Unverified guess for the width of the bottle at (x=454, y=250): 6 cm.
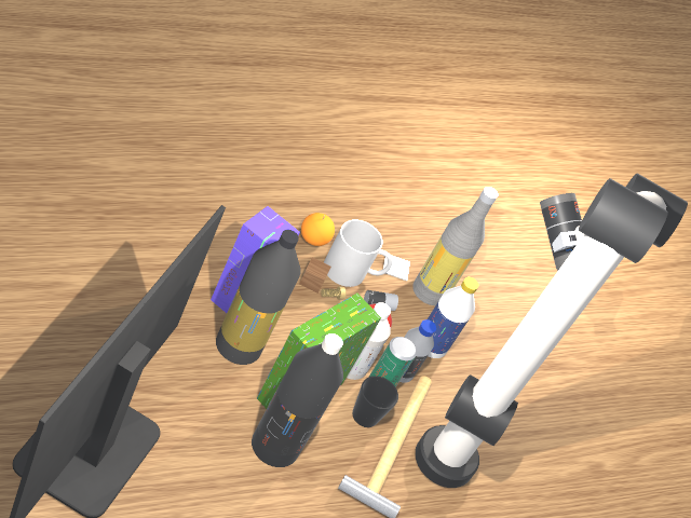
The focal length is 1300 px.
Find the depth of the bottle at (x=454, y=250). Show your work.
True size ≈ 7.5 cm
Edge pixels: (441, 234), (474, 255)
Size in pixels = √((474 - 441)² + (255 - 234)²) = 39 px
Depth = focal length × true size / size in pixels = 1300 × 7.5 / 39 = 250.0 cm
